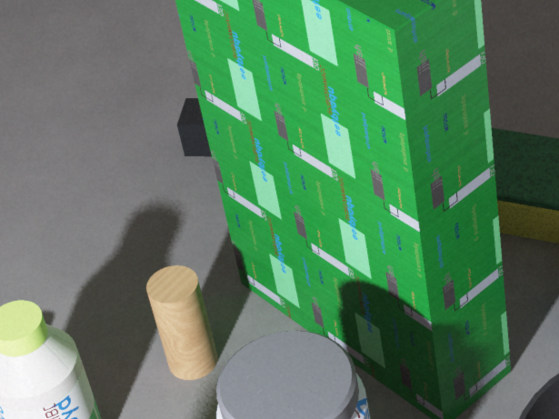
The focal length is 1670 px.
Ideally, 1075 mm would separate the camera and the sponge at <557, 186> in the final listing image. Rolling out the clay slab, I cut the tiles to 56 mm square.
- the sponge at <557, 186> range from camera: 1030 mm
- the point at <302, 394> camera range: 811 mm
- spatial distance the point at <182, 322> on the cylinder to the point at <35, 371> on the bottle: 100 mm
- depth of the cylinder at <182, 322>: 972 mm
